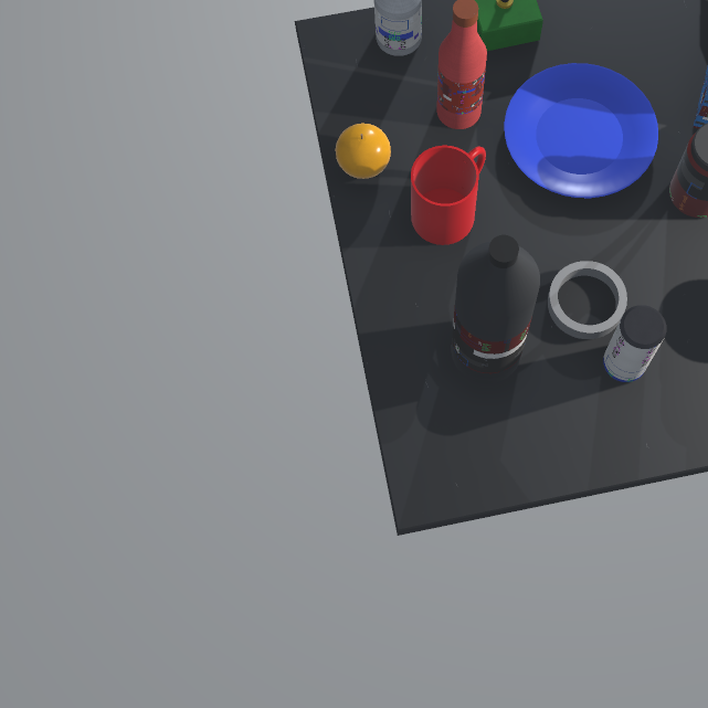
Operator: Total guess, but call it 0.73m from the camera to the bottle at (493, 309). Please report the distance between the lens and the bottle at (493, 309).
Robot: It's 1.22m away.
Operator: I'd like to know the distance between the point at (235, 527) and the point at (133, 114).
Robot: ~0.98m
